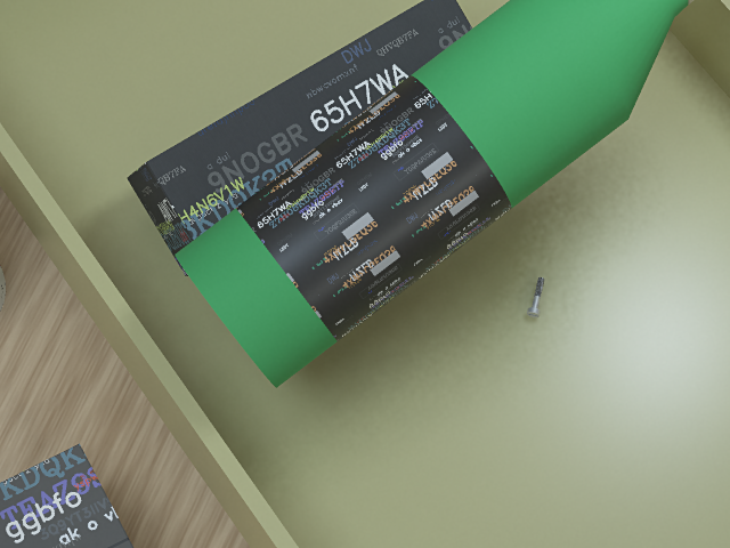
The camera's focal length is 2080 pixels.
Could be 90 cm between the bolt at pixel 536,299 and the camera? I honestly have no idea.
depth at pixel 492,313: 118.8 cm.
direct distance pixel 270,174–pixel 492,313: 15.4 cm.
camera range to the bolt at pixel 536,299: 118.6 cm.
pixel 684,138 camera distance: 123.9 cm.
